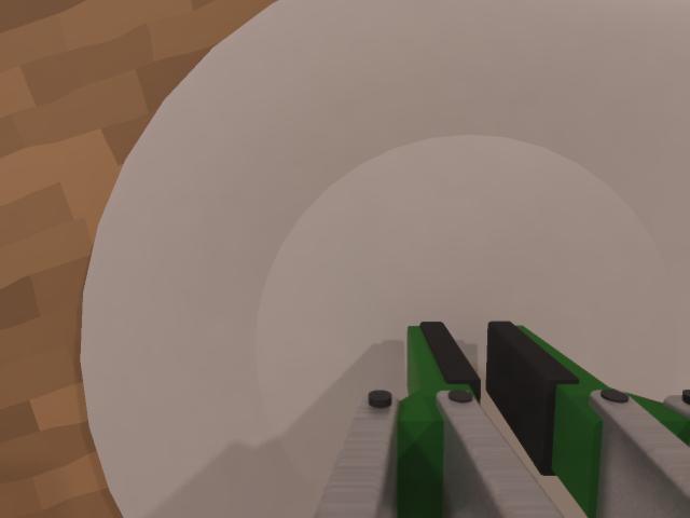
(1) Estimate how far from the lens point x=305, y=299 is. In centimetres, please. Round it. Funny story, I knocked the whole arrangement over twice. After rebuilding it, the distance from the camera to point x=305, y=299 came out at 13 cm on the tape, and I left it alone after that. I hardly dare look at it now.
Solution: 13 cm.
